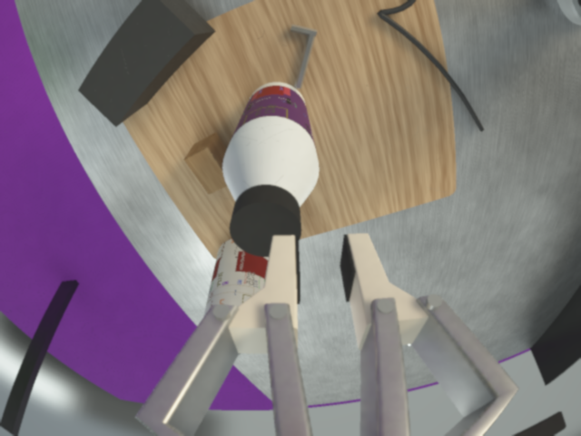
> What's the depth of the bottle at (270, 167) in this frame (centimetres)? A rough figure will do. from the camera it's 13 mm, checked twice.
That 13 mm doesn't fit this picture. I'd estimate 13 cm.
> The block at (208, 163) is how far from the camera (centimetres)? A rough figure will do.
24 cm
